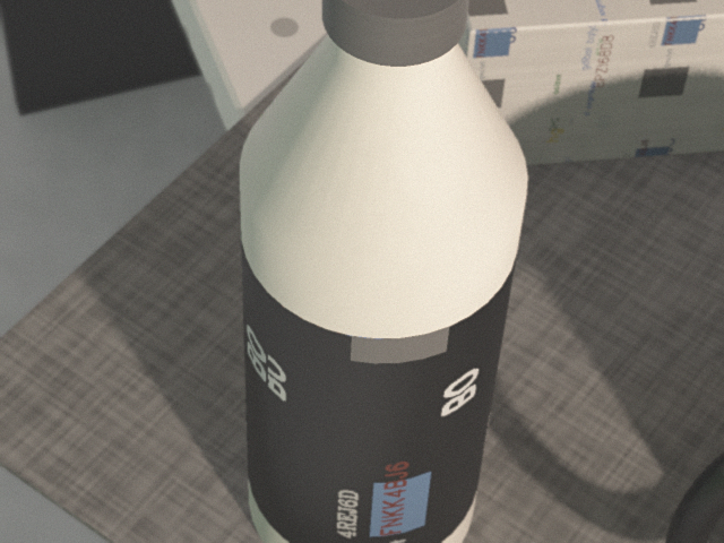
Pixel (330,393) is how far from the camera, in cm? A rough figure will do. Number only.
41
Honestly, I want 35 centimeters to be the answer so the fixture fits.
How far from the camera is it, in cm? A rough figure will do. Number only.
41
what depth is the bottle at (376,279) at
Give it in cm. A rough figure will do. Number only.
37
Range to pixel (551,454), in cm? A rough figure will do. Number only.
51
